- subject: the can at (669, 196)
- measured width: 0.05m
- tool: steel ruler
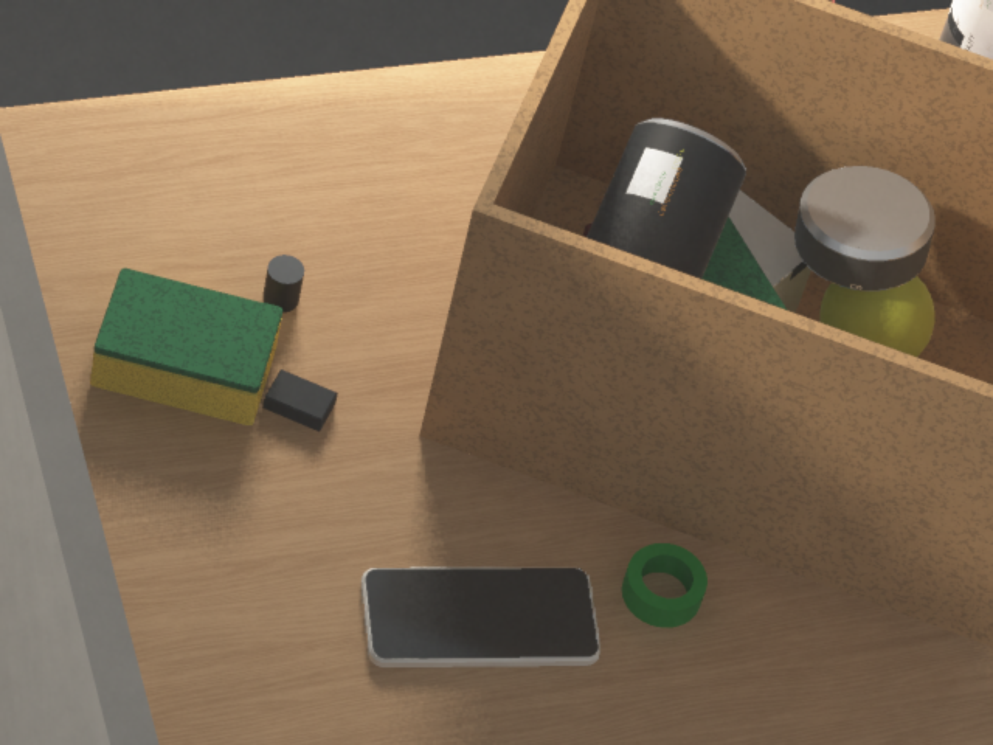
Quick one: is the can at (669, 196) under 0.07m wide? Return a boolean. True
